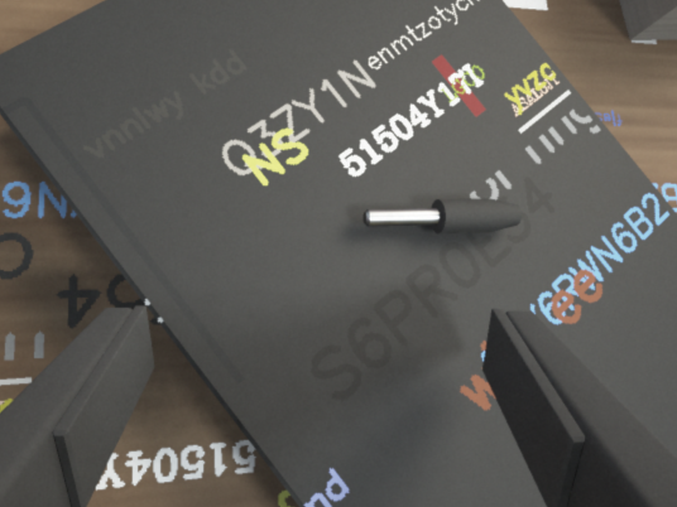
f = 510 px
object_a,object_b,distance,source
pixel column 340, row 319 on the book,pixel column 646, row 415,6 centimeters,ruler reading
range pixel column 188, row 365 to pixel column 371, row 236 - 4.3 centimeters.
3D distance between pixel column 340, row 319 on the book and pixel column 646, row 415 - 6 centimeters.
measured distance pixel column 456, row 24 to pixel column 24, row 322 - 10.1 centimeters.
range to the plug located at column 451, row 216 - 8.8 centimeters.
